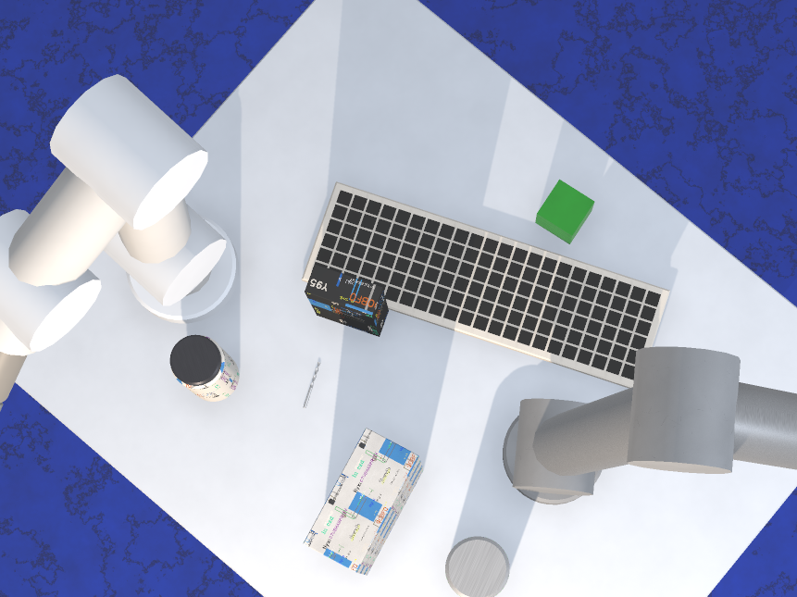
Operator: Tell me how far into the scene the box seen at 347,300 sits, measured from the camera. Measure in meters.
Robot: About 1.94 meters.
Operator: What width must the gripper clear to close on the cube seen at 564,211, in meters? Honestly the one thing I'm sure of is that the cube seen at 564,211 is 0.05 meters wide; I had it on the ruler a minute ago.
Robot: 0.05 meters.
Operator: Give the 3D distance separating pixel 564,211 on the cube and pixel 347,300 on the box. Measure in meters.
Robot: About 0.29 meters.
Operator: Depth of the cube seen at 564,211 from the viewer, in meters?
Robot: About 1.96 meters.
